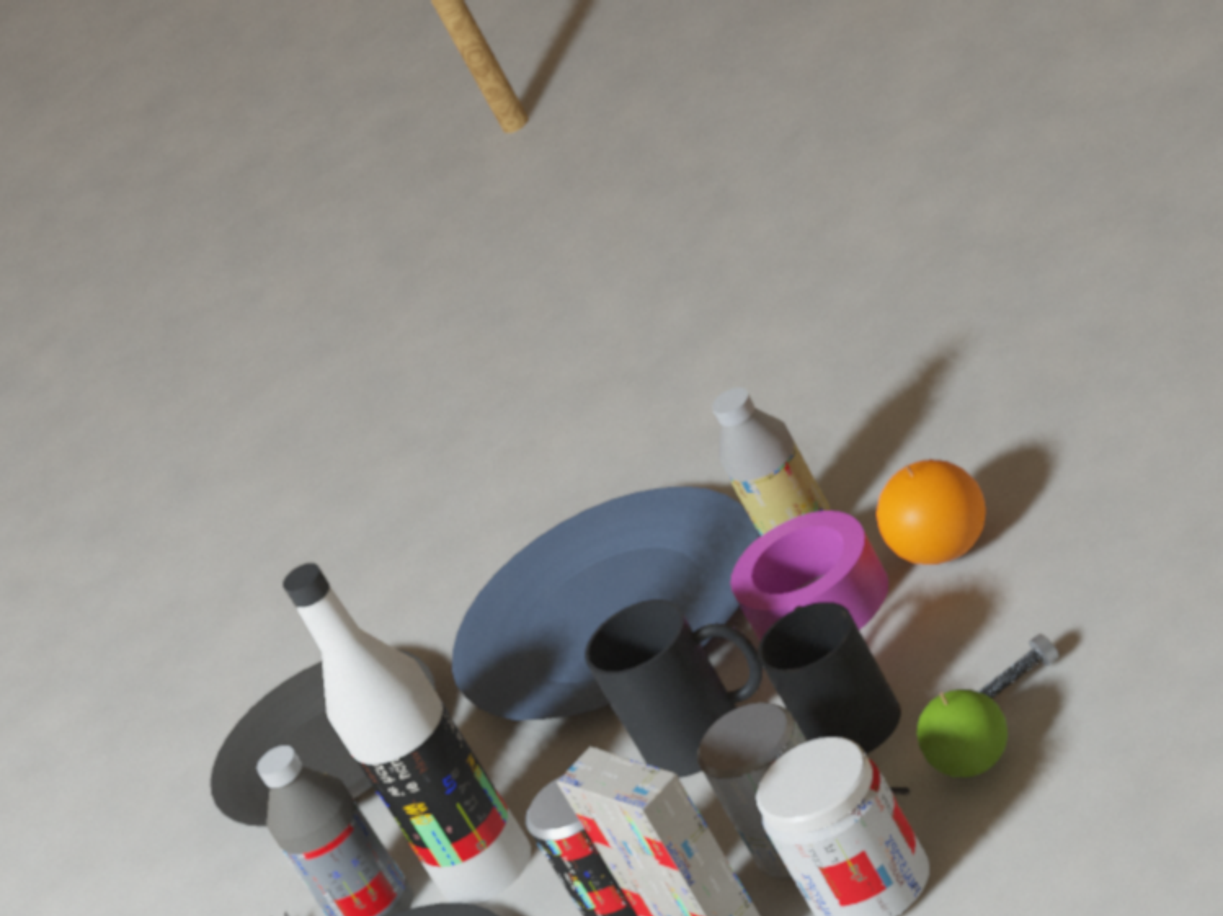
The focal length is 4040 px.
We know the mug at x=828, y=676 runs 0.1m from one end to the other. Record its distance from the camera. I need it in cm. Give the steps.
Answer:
True size ≈ 10.0 cm (given)
Edges: (790, 611), (869, 752)
Size in the image = √((869 − 790)² + (752 − 611)²) = 162 px
Distance from the camera = focal length × true size / size in the image = 4040 × 10.0 / 162 = 249.4 cm
